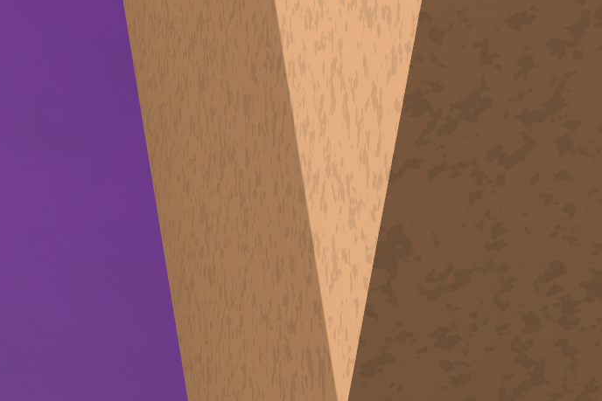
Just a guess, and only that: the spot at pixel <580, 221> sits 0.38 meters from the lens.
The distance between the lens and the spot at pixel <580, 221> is 0.22 meters.
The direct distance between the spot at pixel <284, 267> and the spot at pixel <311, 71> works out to 0.03 meters.
